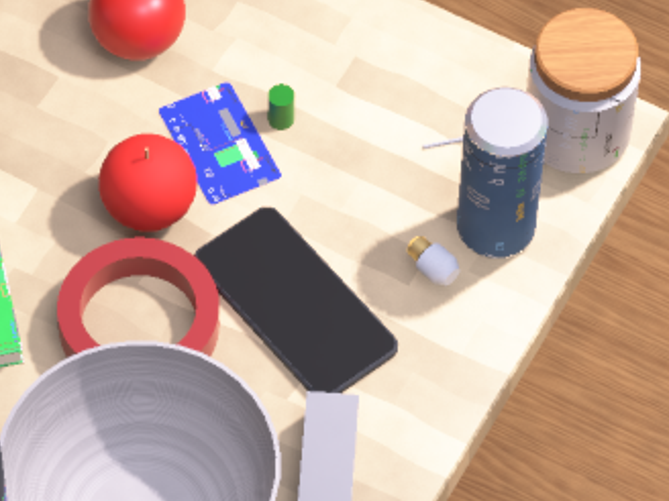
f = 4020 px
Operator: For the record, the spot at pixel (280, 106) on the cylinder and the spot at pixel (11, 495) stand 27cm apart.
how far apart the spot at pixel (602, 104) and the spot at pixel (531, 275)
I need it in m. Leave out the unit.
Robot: 0.1
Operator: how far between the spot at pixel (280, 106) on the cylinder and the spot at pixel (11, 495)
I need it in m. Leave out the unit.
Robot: 0.27
